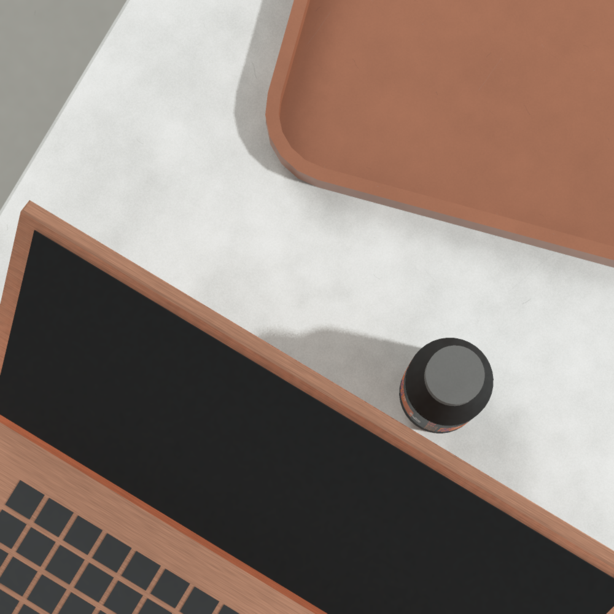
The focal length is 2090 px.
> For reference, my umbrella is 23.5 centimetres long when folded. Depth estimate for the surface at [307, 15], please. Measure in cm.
The depth is 120.5 centimetres.
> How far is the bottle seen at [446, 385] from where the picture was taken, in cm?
The depth is 106 centimetres.
